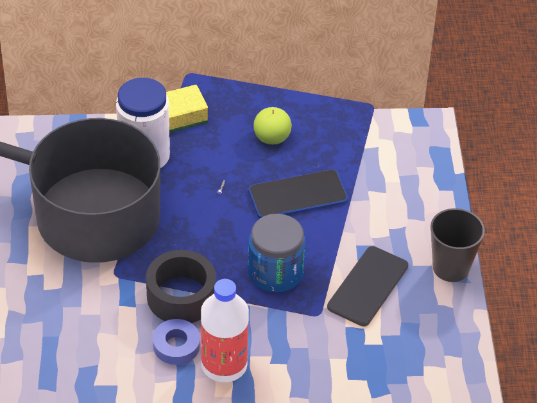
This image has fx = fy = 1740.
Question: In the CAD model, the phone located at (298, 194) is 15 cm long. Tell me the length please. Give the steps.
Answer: True size = 15.0 cm (your figure)
No estimate is needed, so the answer is 15.0 cm.
